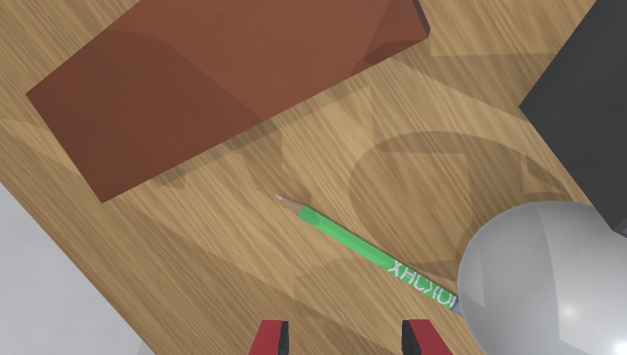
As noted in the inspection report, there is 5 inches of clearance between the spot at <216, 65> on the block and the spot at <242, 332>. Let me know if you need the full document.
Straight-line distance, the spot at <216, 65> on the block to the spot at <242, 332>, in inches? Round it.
5 inches

